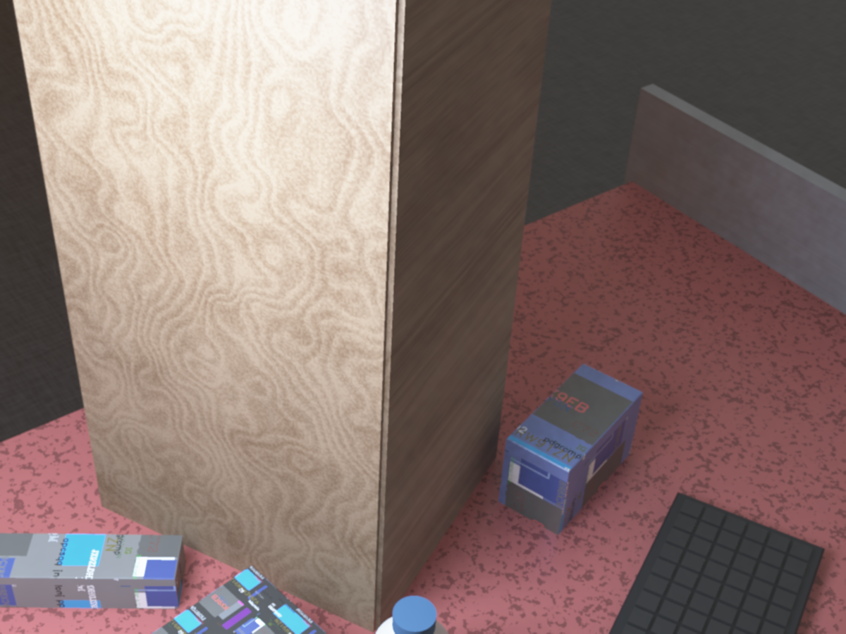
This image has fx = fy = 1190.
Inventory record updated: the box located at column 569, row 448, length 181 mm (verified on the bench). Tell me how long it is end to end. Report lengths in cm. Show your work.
Real span: about 18.1 cm (your figure)
No estimate is needed, so the answer is 18.1 cm.
